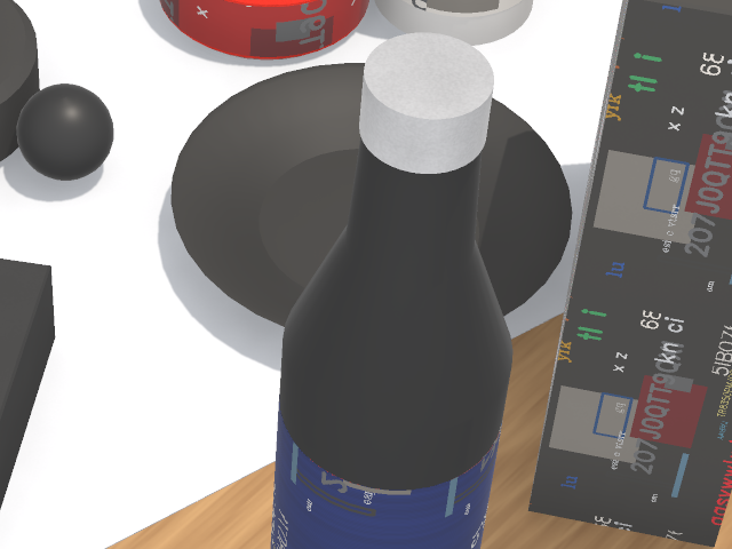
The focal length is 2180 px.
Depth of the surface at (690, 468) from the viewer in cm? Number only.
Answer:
67.3
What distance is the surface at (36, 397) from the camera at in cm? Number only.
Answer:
72.2
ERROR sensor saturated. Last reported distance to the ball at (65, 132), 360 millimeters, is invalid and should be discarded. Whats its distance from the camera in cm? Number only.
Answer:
77
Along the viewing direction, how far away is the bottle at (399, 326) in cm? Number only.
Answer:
53.2
